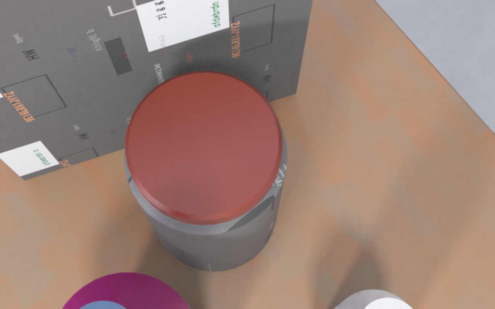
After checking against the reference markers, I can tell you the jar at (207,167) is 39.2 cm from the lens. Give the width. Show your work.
Depth ≈ 39.2 cm (from the question)
Endpoints: (142, 209), (281, 127)
Size in the image = sqrt((281 - 142)^2 + (209 - 127)^2) = 161 px
Focal length ≈ 750 px
Actual size = depth * size in the image / focal length = 39.2 * 161 / 750 = 8.4 cm
